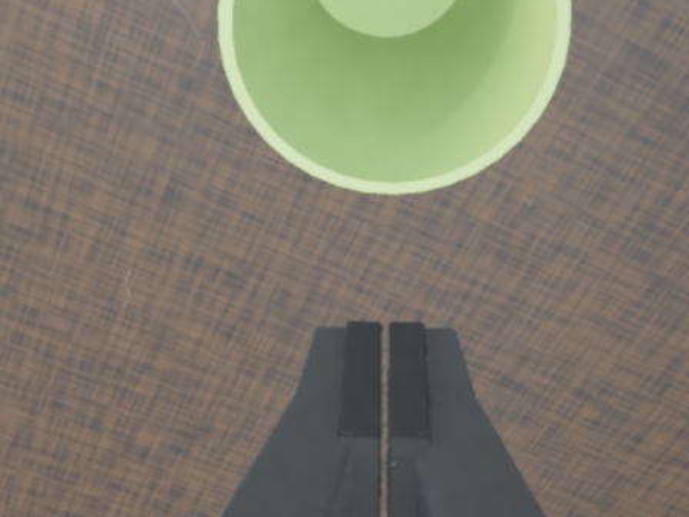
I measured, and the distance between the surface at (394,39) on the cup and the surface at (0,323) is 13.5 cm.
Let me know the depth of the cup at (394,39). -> 21.4 cm
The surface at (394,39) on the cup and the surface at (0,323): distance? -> 13.5 cm
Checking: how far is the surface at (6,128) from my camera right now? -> 23.2 cm
